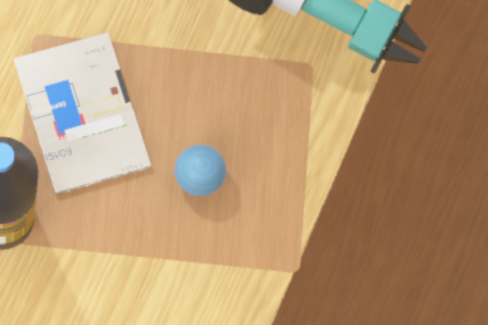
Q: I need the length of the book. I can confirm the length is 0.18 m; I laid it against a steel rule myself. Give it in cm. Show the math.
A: True span ≈ 18.0 cm (given)
So the length is 18.0 cm.
